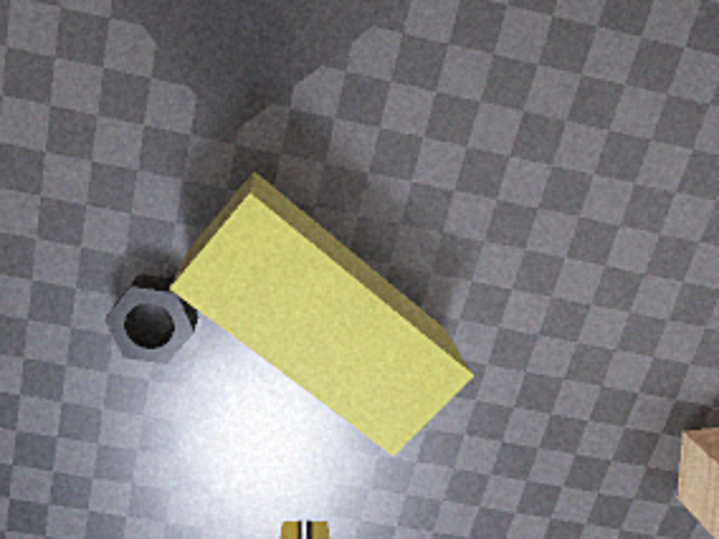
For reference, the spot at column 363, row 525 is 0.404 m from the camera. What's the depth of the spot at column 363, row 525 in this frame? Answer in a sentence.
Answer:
That's 0.404 m.
